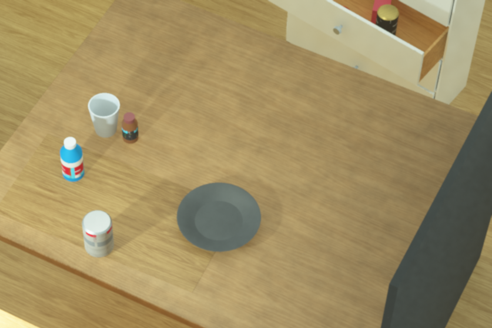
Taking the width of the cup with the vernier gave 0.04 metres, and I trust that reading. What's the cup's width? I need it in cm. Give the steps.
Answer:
True size ~ 4.0 cm (your figure)
There's nothing to calculate: the width is 4.0 cm.
